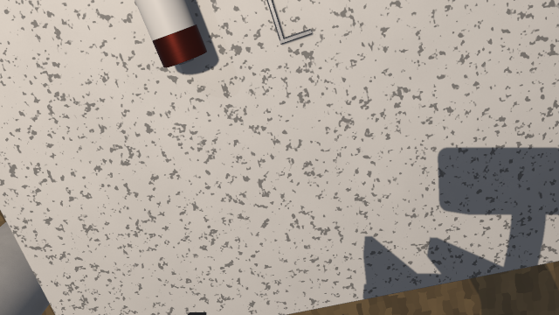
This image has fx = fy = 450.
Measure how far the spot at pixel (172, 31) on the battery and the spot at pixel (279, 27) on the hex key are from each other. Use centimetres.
6
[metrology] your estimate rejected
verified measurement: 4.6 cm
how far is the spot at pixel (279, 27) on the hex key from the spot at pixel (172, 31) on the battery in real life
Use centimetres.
4.6
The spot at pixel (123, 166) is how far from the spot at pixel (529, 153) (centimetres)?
19.9
